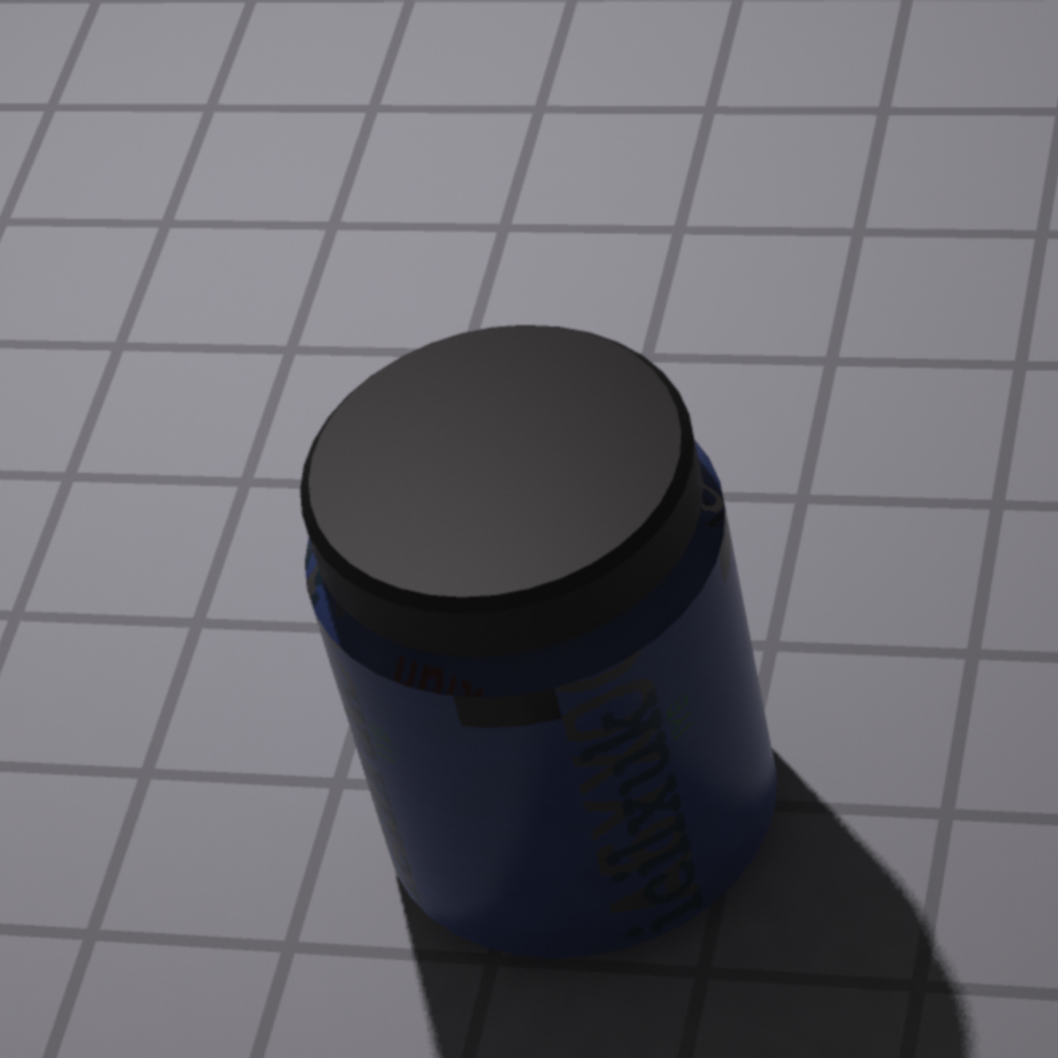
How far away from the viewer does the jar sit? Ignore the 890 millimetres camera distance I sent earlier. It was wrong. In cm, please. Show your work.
True span ≈ 11.6 cm
Edges: (472, 332), (597, 953)
Span in pixels = √((597 - 472)² + (953 - 332)²) = 633 px
Focal length ≈ 3870 px
Distance = focal length · true span / span in pixels = 3870 · 11.6 / 633 = 70.9 cm
